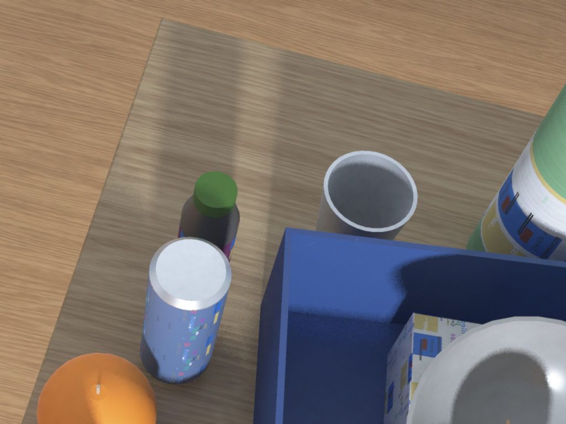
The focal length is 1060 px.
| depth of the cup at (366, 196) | 825 mm. |
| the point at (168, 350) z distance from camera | 724 mm. |
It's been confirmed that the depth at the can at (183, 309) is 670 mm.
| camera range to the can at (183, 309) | 670 mm. |
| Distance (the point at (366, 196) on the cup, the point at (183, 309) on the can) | 217 mm. |
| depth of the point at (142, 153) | 882 mm. |
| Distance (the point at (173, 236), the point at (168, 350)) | 142 mm. |
